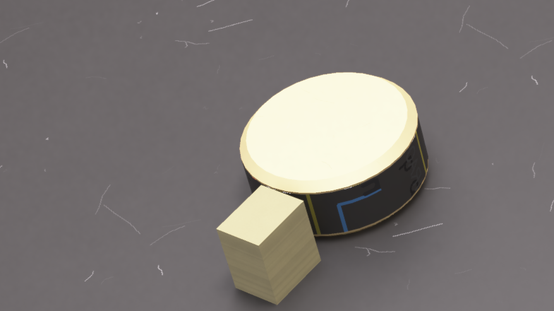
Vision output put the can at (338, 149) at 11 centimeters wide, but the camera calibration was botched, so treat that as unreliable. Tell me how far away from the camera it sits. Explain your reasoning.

Real size ≈ 8.4 cm
Opposite edges: (246, 176), (422, 132)
Size in pixels = √((422 − 246)² + (176 − 132)²) = 181 px
Focal length ≈ 2570 px
Distance from the camera = focal length × real size / size in pixels = 2570 × 8.4 / 181 = 119.3 cm
